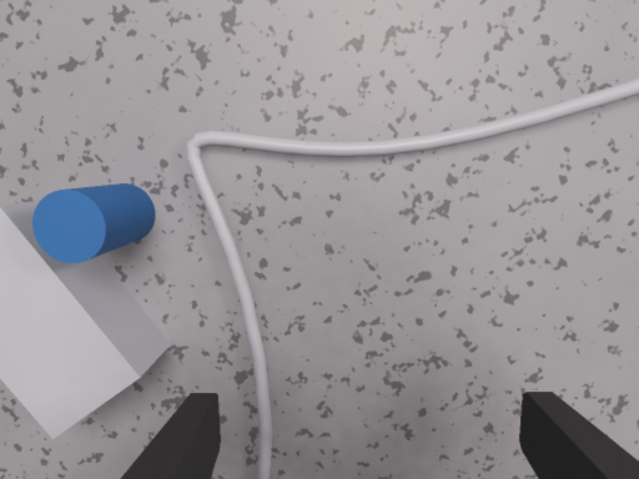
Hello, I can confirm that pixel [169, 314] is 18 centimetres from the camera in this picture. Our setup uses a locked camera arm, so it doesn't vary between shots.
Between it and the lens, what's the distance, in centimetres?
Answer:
The distance from the camera to pixel [169, 314] is 18 centimetres.
